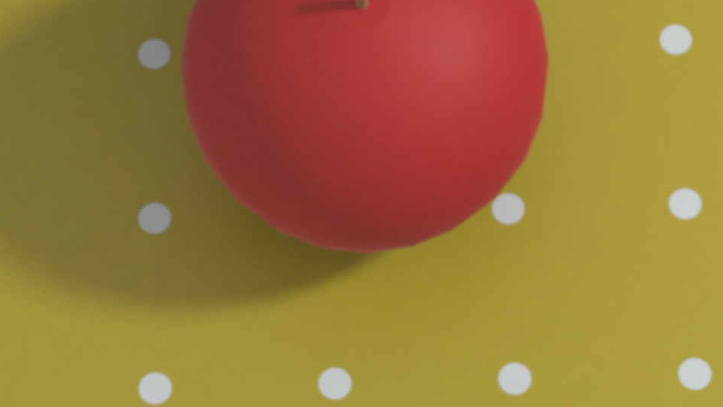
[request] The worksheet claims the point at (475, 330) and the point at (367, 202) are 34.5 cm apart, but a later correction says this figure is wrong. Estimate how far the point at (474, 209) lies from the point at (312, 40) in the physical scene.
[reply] 5.5 cm
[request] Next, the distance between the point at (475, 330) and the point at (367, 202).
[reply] 5.8 cm
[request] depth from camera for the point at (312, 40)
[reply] 71.8 cm
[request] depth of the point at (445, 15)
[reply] 72 cm
